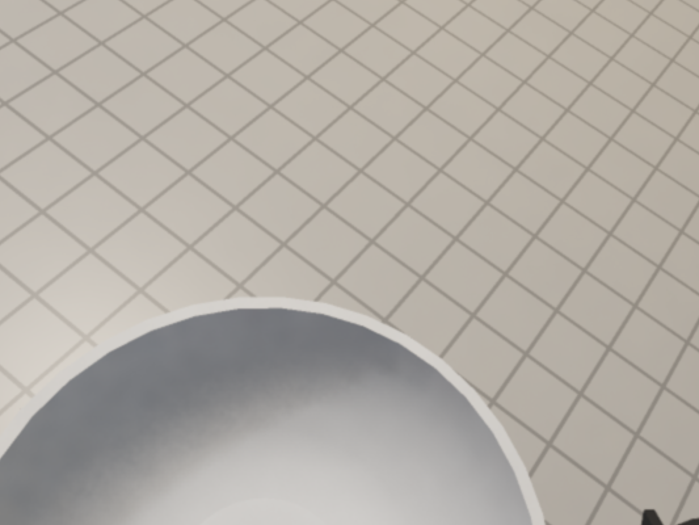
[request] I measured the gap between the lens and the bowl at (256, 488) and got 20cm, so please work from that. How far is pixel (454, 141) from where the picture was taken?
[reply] 28.2cm
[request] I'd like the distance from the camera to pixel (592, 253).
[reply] 26.3cm
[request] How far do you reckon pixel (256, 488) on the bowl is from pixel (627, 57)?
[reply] 25.1cm
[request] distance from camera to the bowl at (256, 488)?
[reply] 20cm
